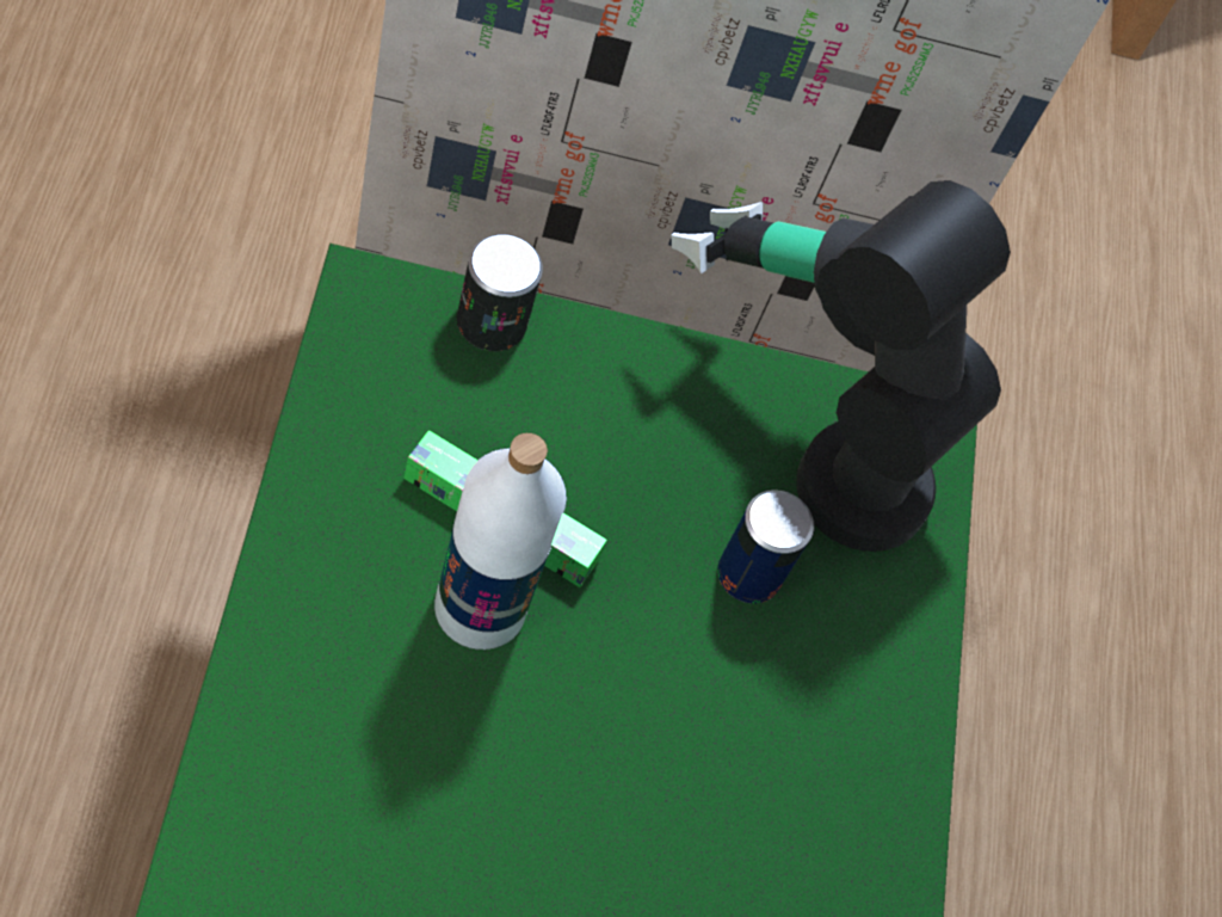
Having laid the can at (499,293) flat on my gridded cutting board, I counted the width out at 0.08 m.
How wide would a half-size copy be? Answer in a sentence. That comes to 0.04 m.
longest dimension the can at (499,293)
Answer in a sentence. The overall length of the can at (499,293) works out to 0.14 m.
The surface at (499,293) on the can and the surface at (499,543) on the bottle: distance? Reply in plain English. Straight-line distance, the surface at (499,293) on the can to the surface at (499,543) on the bottle: 0.39 m.
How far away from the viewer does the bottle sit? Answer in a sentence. The distance between the lens and the bottle is 1.81 m.
